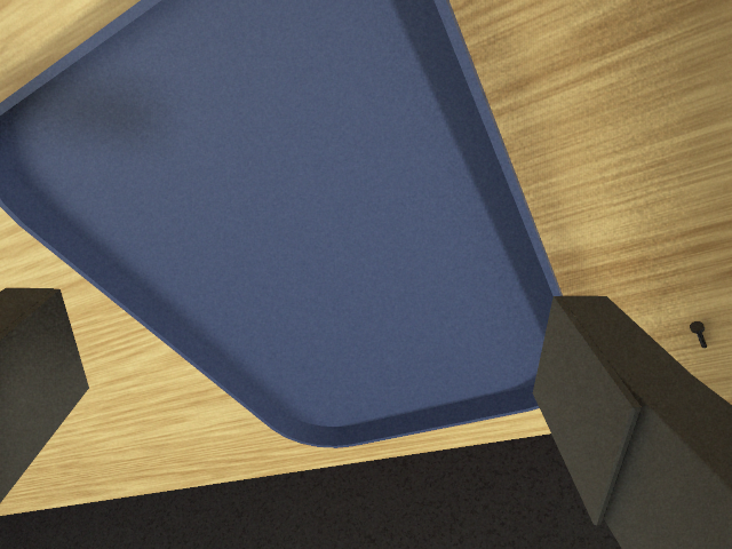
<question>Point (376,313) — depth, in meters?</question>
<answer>It's 0.299 m away.</answer>
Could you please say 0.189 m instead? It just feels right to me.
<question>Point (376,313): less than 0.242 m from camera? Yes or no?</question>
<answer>No</answer>
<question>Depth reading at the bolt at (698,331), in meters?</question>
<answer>It's roughly 0.283 m from the lens.</answer>
